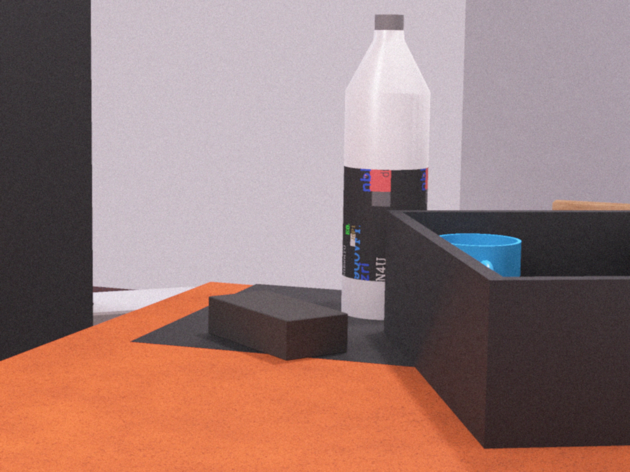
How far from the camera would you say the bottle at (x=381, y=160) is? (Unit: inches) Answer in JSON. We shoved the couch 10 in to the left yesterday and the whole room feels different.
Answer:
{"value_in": 54.2}
